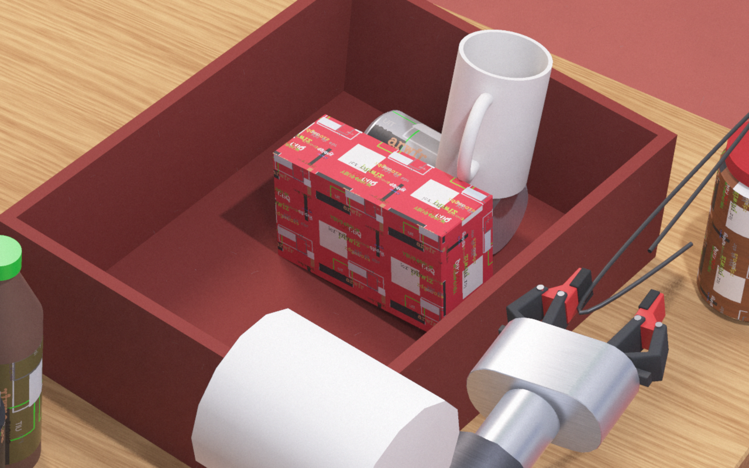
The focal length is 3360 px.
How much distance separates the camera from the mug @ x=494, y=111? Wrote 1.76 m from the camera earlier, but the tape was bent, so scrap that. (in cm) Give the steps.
Physical span ≈ 11.5 cm
Edges: (476, 187), (510, 31)
Span in pixels = √((510 - 476)² + (187 - 31)²) = 160 px
Distance from the camera = focal length × physical span / span in pixels = 3360 × 11.5 / 160 = 241.5 cm
